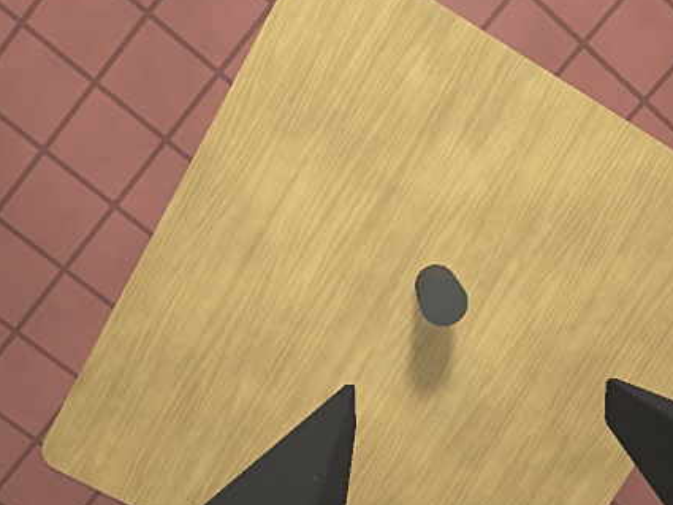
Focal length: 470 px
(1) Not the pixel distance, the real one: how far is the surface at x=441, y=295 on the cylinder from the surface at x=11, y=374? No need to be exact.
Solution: Around 0.29 meters, point to point.
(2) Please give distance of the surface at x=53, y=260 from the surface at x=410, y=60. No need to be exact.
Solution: About 0.27 meters apart.
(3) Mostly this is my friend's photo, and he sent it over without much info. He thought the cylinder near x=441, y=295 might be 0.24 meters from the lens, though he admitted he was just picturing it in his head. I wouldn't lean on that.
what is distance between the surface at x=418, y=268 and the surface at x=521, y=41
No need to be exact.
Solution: approx 0.16 meters
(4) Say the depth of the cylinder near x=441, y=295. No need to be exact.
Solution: The camera is 0.26 meters from the cylinder near x=441, y=295.
